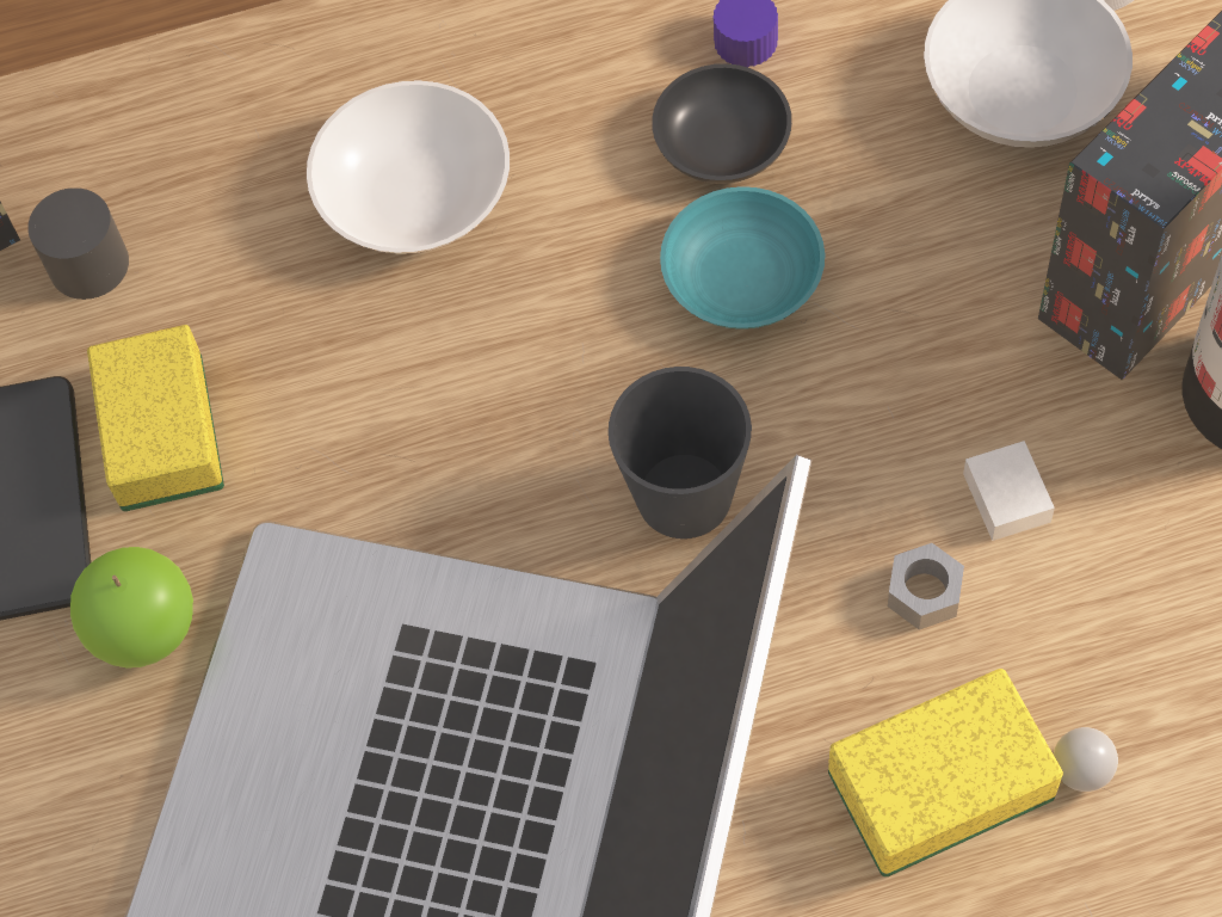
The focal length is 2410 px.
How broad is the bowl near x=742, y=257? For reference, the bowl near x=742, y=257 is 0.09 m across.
Based on your figure, 0.09 m.
